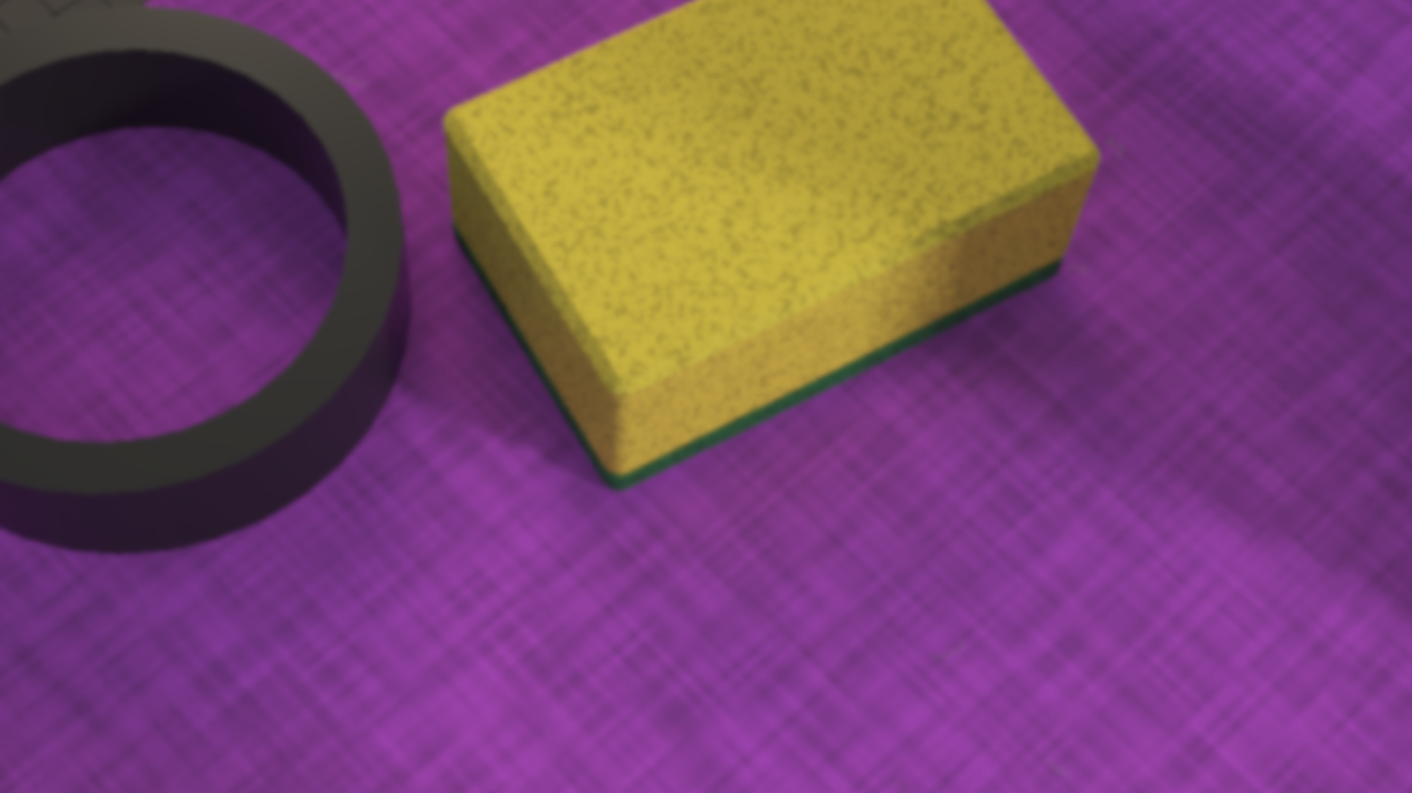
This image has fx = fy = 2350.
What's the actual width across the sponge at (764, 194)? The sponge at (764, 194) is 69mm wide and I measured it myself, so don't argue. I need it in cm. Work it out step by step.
Real size = 6.9 cm (as stated)
So the width is 6.9 cm.
